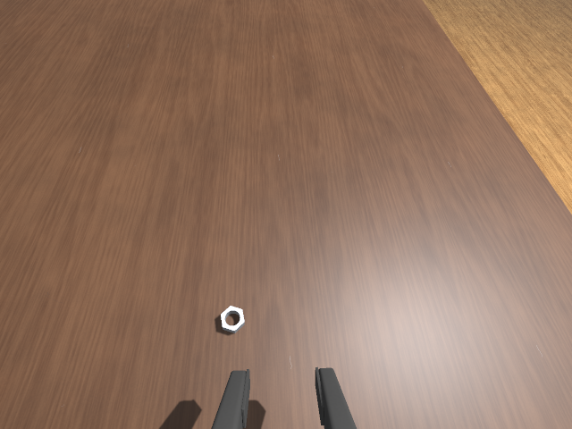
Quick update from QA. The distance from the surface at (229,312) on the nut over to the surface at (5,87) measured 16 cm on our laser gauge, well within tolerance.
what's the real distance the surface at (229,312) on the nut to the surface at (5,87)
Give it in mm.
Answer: 160 mm
